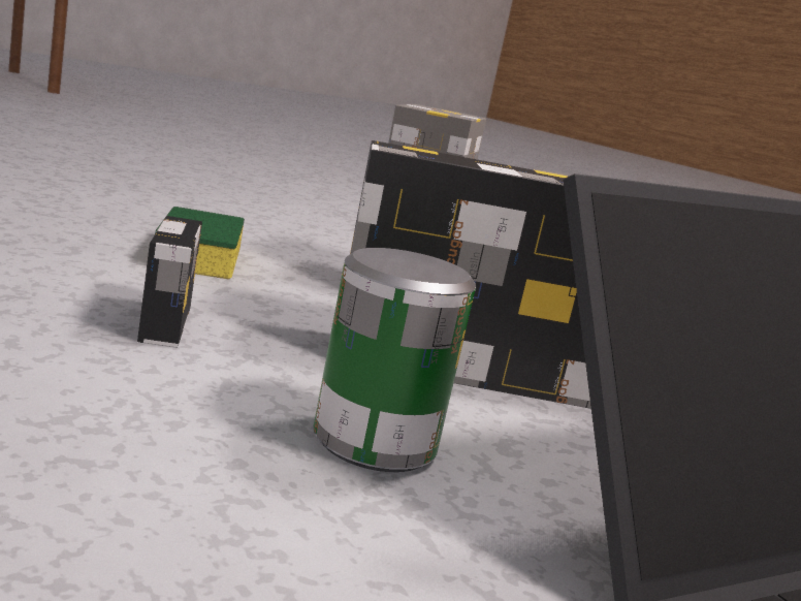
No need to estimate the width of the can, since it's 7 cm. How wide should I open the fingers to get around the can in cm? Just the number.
7
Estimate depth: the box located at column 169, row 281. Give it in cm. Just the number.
56.2
